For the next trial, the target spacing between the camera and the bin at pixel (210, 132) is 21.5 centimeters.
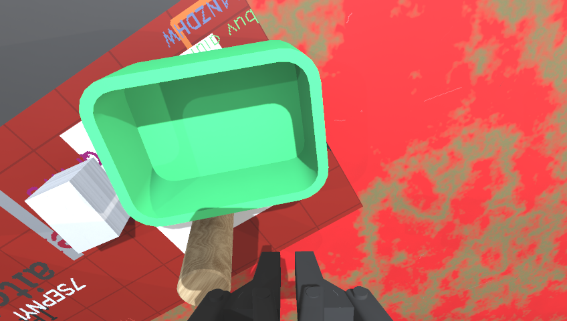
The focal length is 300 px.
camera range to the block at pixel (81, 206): 20.1 centimeters
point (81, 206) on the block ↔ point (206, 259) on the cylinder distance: 9.7 centimeters
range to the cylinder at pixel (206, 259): 17.7 centimeters
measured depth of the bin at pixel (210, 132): 22.3 centimeters
